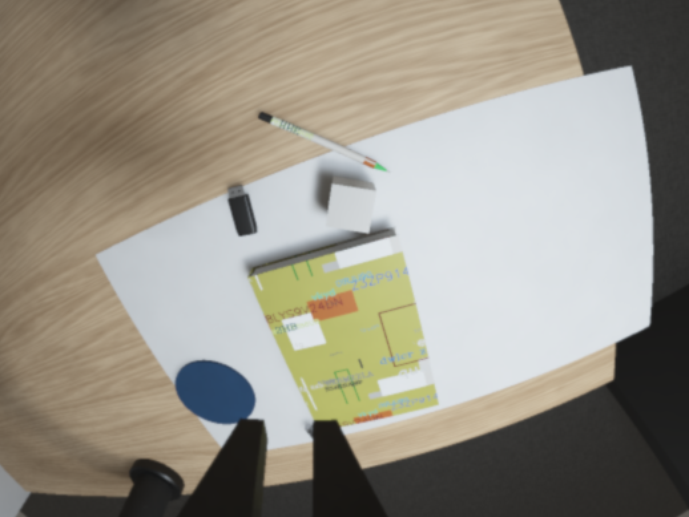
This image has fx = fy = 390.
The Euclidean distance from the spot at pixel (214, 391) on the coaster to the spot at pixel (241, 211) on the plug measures 21.9 cm.
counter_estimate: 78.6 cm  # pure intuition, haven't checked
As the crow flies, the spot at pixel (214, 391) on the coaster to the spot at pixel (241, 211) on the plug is 21.9 cm.
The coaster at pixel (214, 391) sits 41 cm from the camera.
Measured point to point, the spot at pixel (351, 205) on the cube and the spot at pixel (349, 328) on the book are 11.9 cm apart.
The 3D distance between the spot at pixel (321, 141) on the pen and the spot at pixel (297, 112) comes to 3.3 cm.
